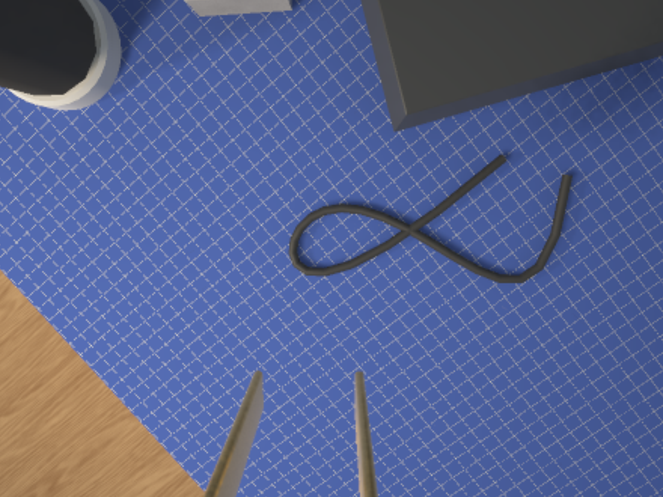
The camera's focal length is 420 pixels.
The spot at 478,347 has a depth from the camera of 0.33 m.
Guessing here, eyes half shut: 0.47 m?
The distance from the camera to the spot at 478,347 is 0.33 m.
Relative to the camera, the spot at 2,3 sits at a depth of 0.215 m.
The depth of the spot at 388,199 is 0.316 m.
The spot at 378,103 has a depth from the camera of 0.305 m.
